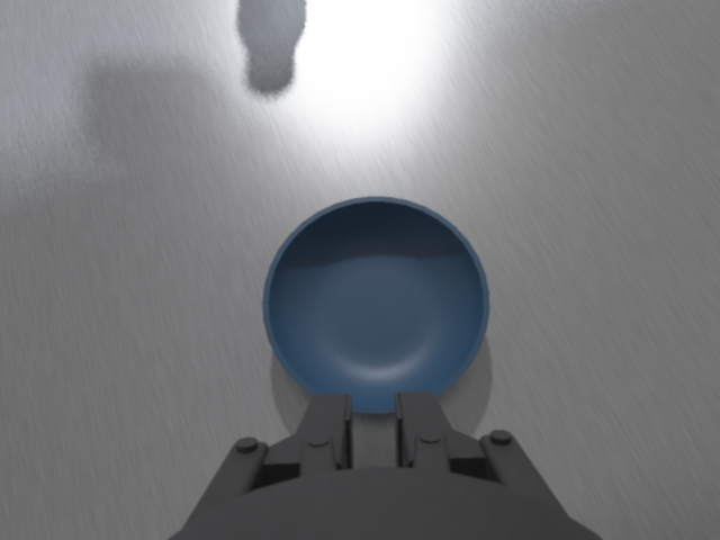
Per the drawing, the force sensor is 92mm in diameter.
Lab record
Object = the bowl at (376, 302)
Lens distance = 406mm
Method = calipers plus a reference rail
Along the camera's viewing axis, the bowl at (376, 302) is 406mm out.
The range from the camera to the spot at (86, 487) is 376mm.
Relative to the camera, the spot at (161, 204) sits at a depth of 448mm.
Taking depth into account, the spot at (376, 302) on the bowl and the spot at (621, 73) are 297mm apart.
